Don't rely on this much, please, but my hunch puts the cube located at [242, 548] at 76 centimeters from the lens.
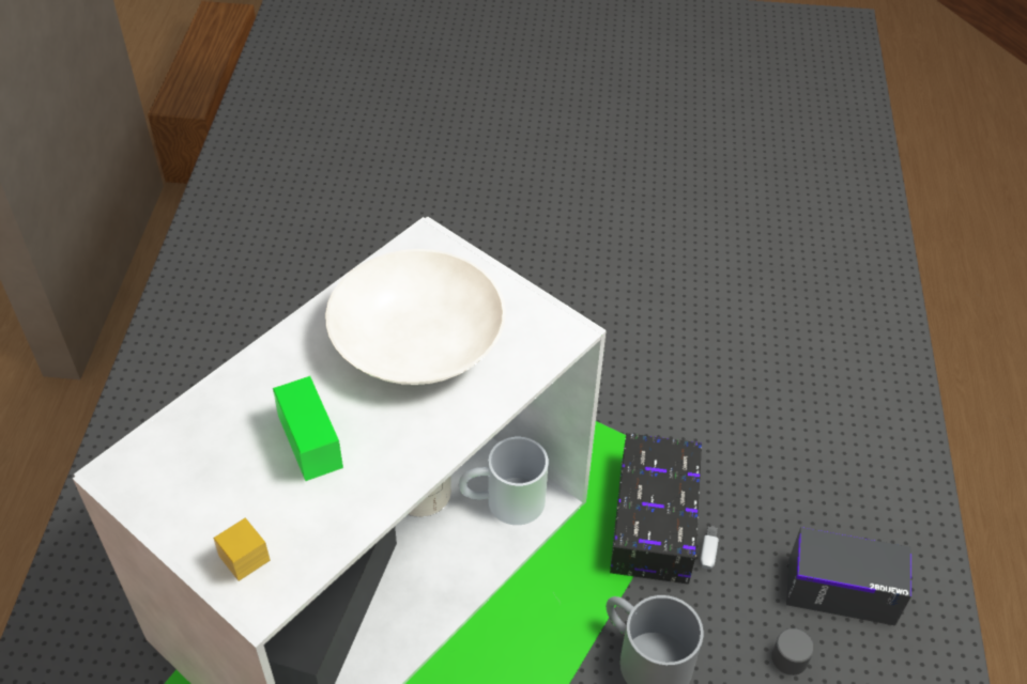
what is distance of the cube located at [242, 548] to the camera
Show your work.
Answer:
Actual size ≈ 3.9 cm
Opposite edges: (222, 561), (261, 536)
Size in pixels = √((261 - 222)² + (561 - 536)²) = 46 px
Focal length ≈ 1200 px
Depth = focal length · actual size / size in pixels = 1200 · 3.9 / 46 = 101.7 cm
